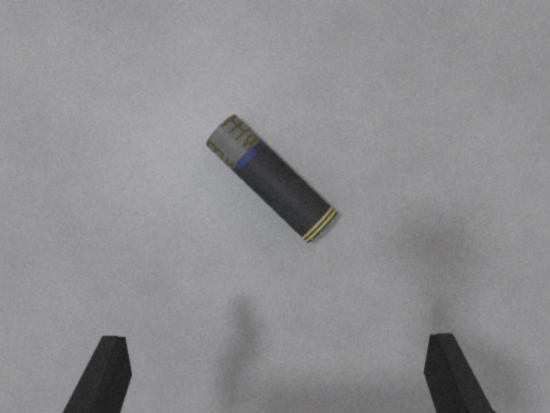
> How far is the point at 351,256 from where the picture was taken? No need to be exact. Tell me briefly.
It's roughly 11 inches from the lens.
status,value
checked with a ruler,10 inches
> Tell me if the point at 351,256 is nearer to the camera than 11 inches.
Yes.
